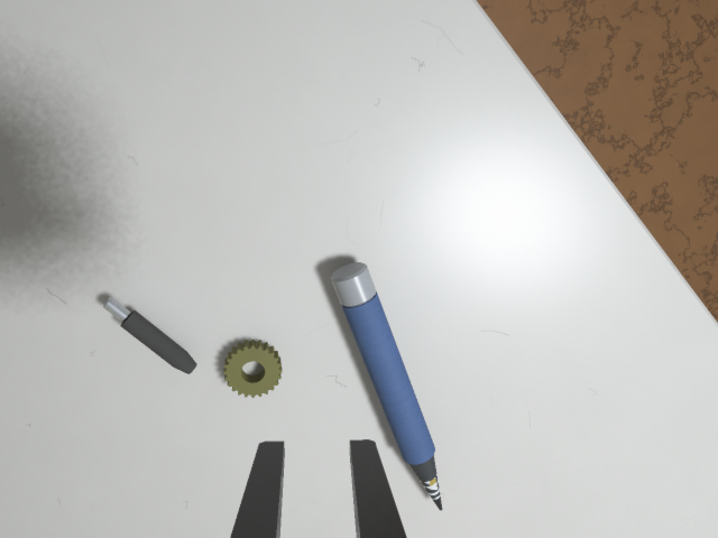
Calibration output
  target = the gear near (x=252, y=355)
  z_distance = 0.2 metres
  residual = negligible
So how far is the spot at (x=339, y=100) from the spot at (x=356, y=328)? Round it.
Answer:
0.08 metres.
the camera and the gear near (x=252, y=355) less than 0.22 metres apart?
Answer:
Yes.
